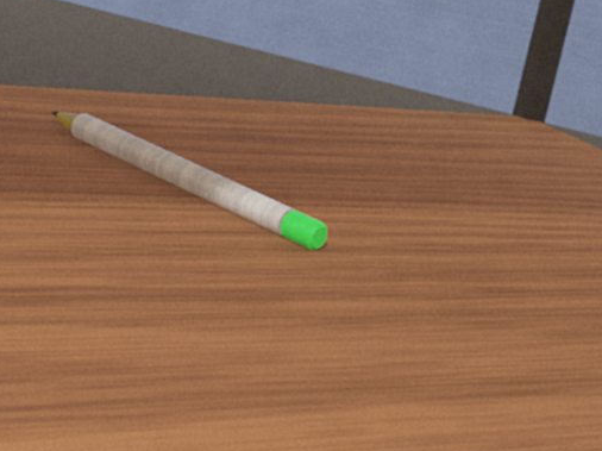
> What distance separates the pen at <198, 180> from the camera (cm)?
45.1 cm.
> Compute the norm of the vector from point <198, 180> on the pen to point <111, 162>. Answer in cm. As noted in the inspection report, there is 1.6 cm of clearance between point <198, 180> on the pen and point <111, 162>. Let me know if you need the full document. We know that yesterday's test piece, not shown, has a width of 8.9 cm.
1.6 cm.
